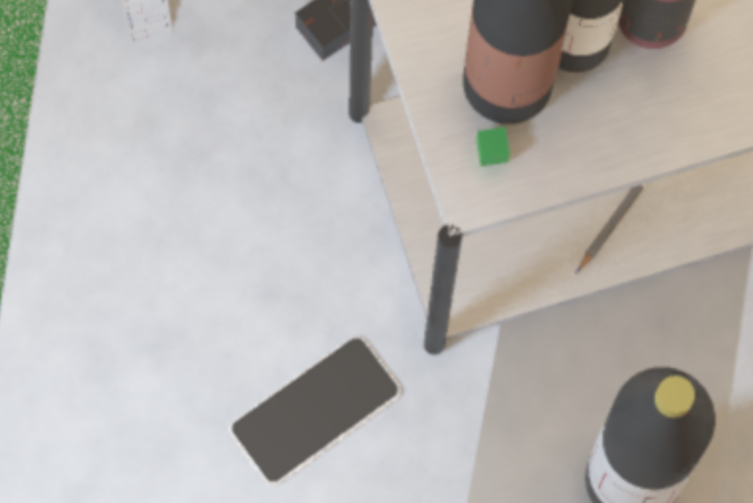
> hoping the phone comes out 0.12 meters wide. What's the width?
0.07 meters.
